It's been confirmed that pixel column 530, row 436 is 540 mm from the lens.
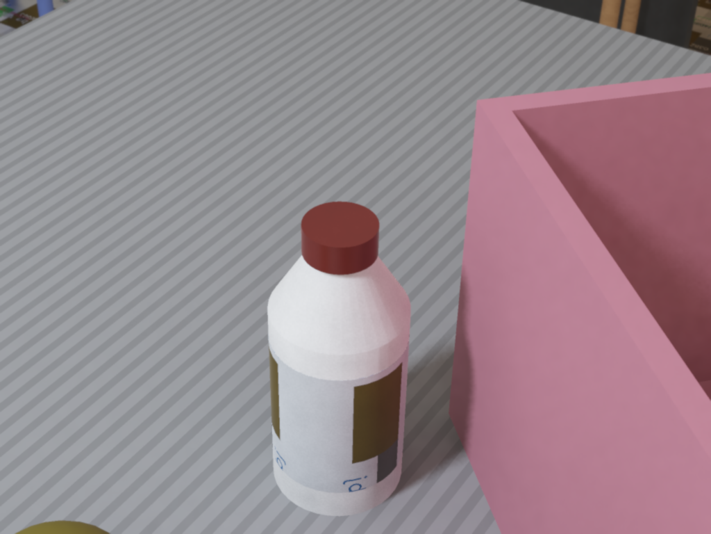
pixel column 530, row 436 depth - 540 mm.
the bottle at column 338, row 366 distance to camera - 548 mm.
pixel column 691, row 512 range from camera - 393 mm.
